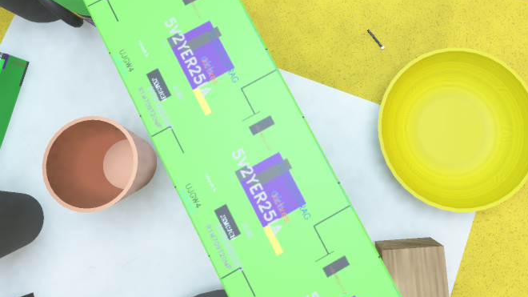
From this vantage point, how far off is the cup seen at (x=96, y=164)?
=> Approximately 470mm.
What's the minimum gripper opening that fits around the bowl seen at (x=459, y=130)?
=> I'd put it at 140mm.
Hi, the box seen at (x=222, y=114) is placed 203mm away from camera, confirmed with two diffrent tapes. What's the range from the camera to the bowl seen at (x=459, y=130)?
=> Depth: 488mm.
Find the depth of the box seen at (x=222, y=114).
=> The camera is 203mm from the box seen at (x=222, y=114).
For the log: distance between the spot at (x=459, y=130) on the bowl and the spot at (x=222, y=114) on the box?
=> 332mm
